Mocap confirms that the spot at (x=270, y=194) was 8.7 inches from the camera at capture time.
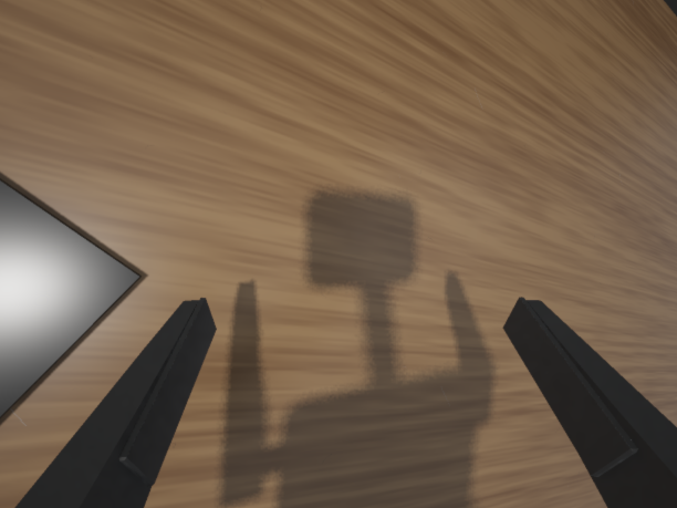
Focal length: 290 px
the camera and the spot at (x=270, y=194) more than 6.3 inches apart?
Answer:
Yes
